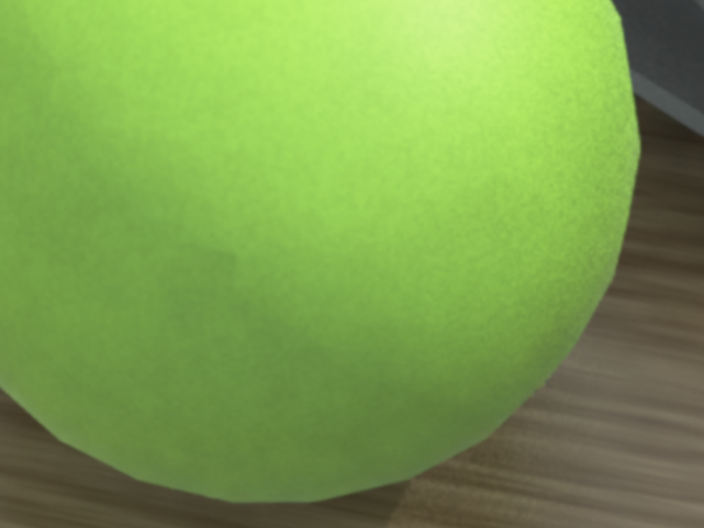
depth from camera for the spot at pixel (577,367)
Approximately 27.6 cm
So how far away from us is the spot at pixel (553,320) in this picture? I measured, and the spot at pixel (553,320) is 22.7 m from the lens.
About 22.7 cm, going by the photo. Is 22.7 m a typo?
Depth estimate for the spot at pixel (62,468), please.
Approximately 26.3 cm
